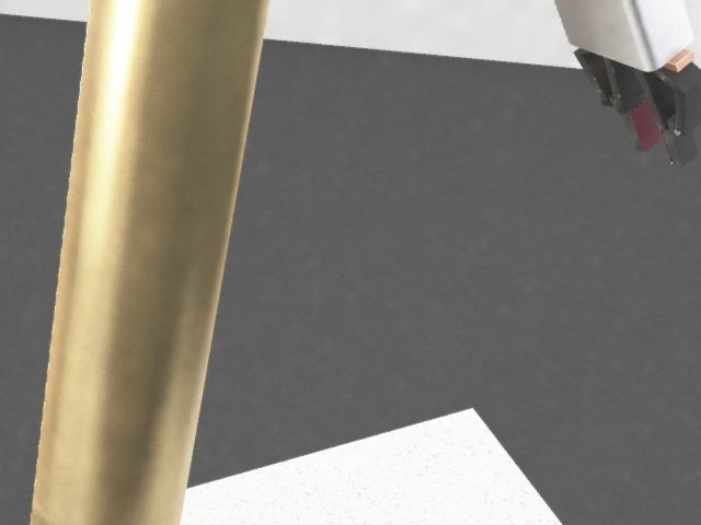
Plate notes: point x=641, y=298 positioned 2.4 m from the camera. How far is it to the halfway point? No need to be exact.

1.2 m

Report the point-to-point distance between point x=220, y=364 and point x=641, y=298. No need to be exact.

0.64 m

